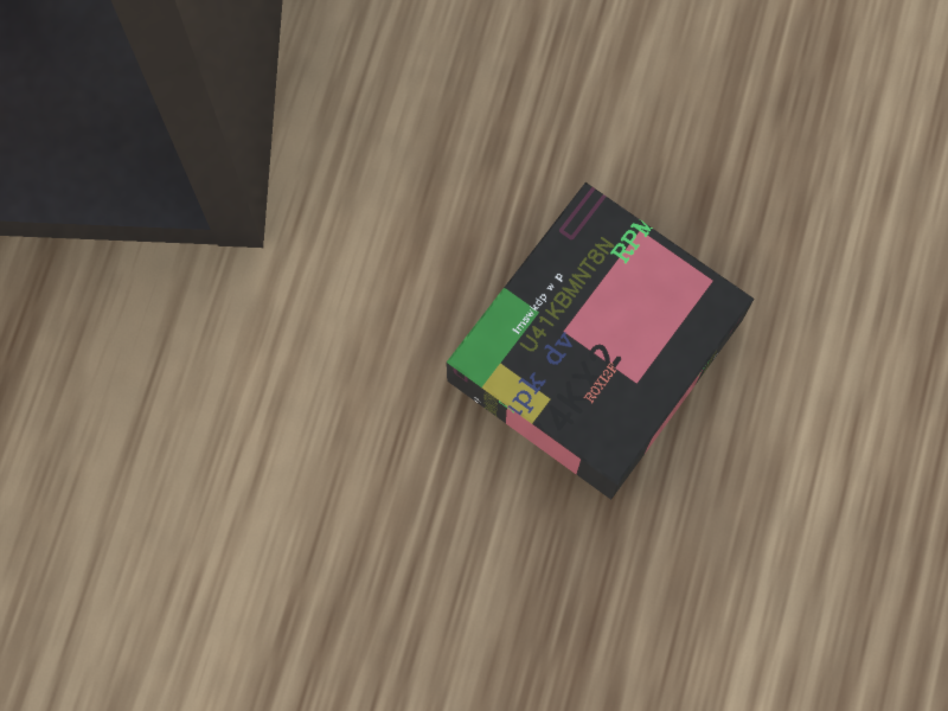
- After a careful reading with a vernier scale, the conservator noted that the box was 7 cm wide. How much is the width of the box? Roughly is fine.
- 7 cm
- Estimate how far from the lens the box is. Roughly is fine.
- approx. 59 cm
